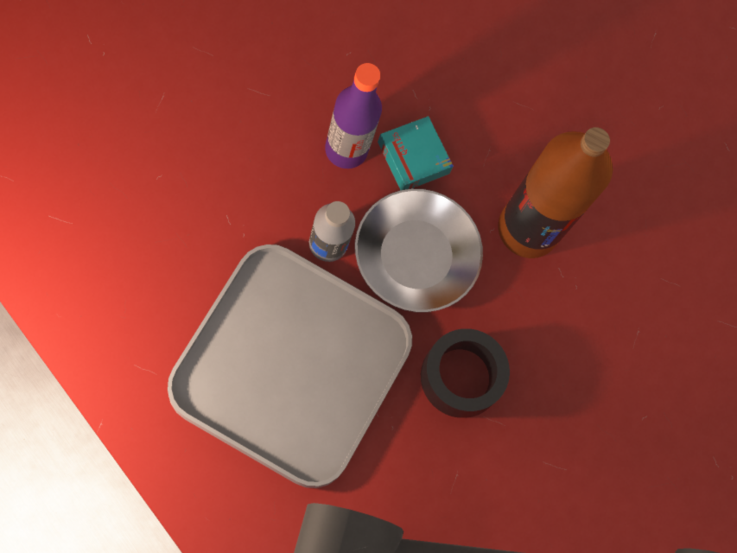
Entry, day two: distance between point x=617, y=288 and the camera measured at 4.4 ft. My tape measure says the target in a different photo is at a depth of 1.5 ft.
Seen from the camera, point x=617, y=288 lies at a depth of 4.4 ft.
